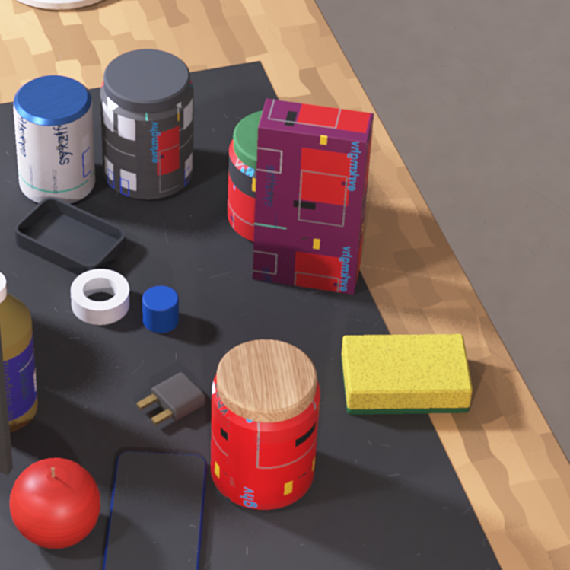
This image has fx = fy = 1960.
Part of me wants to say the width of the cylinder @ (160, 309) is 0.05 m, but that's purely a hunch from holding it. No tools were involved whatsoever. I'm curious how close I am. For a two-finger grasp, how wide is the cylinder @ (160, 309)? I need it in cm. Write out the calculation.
Depth: about 176.2 cm
Edges: (143, 309), (178, 309)
Span in the image = 178 - 143 = 35 px
Physical span = depth * span in the image / focal length = 176.2 * 35 / 1960 = 3.1 cm
